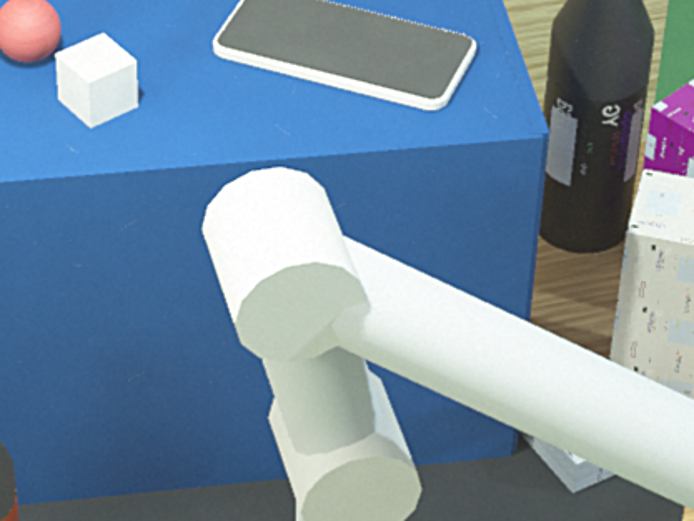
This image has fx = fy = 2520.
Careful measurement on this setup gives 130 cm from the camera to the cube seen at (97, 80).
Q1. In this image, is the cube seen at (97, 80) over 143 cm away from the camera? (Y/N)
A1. N.

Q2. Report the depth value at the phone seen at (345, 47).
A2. 136 cm.

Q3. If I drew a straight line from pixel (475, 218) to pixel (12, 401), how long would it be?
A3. 27 cm.

